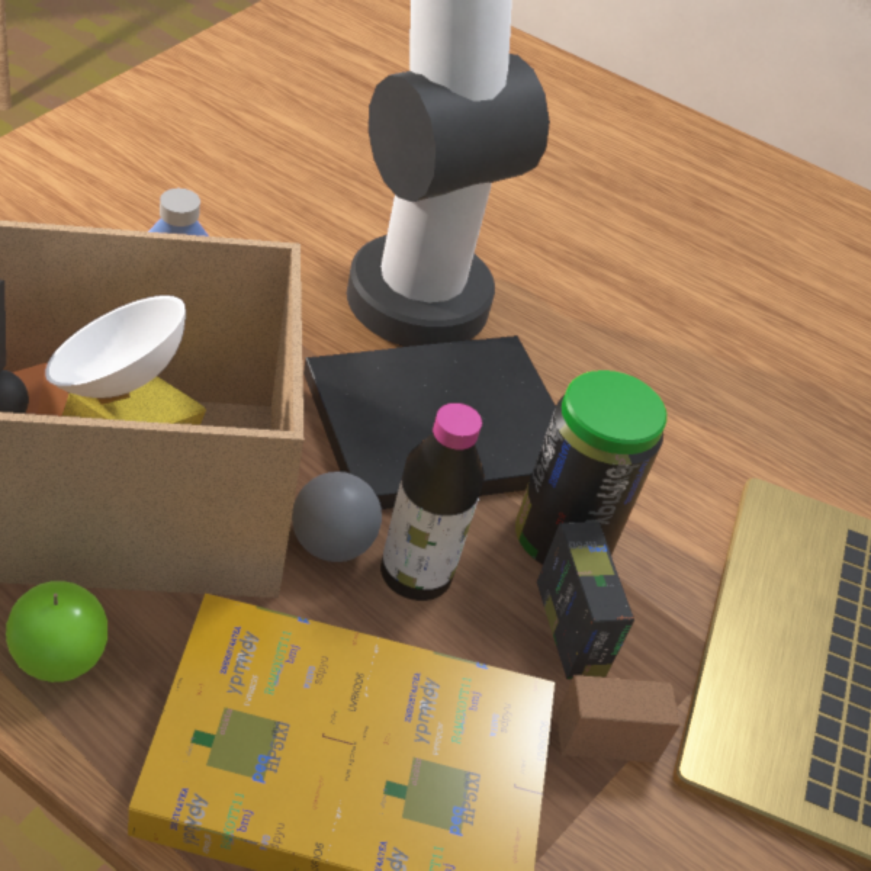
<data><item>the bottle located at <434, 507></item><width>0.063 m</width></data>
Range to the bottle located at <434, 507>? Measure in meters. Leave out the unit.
1.045
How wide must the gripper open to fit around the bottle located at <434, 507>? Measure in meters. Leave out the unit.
0.063
